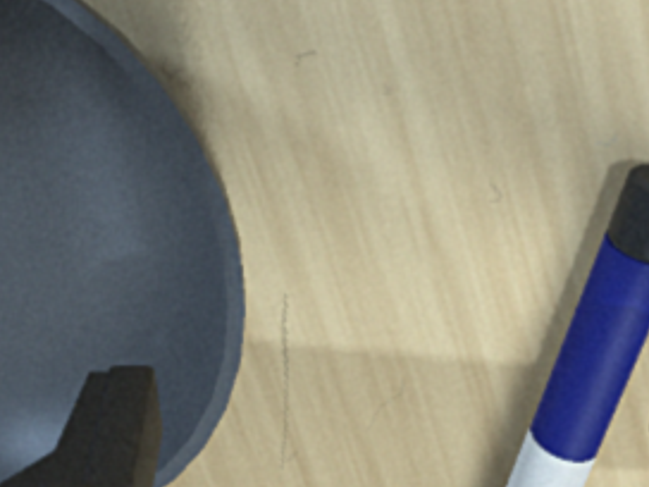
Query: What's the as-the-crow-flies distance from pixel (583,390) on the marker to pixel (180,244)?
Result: 77 mm
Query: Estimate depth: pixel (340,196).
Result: 197 mm
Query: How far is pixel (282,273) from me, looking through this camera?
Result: 207 mm
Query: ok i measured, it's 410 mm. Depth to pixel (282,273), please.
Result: 410 mm
